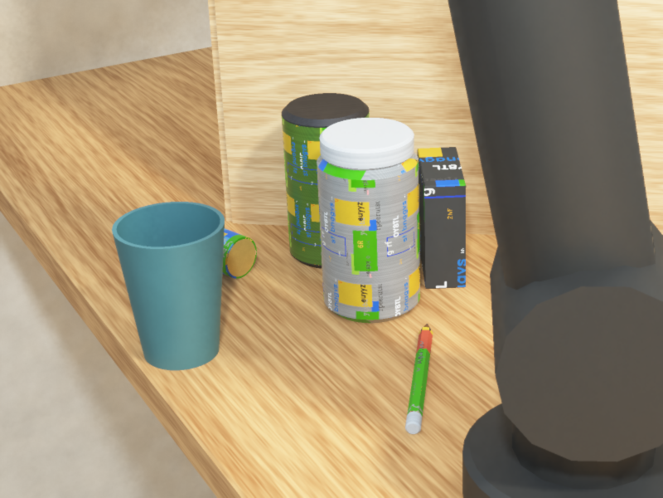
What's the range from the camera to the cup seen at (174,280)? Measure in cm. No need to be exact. approximately 86 centimetres
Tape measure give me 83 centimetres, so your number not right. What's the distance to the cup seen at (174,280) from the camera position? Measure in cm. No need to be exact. 83 centimetres
